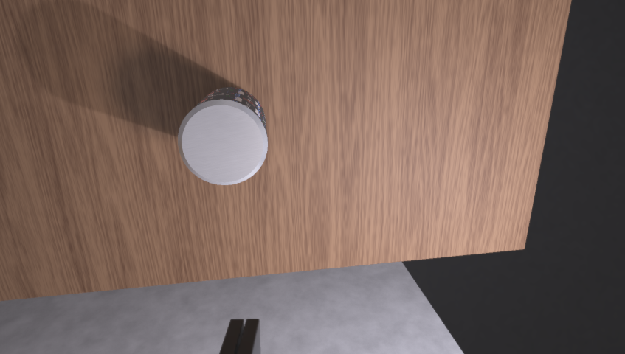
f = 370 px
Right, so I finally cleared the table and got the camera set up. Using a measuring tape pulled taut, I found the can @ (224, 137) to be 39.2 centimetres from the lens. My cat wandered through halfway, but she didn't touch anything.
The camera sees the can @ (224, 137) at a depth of 39.2 centimetres.
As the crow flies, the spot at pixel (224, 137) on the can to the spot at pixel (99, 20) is 24.3 centimetres.
